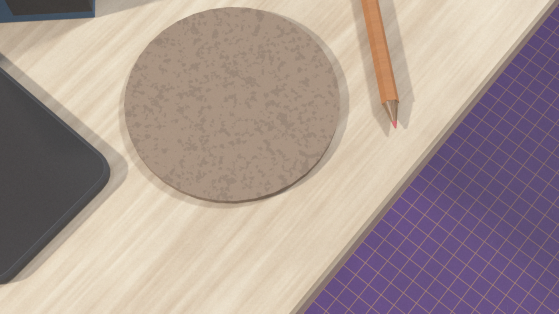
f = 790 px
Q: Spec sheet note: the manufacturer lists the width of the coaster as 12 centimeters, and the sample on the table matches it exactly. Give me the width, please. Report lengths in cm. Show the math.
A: True span ≈ 12.0 cm (given)
Answer: 12.0 cm
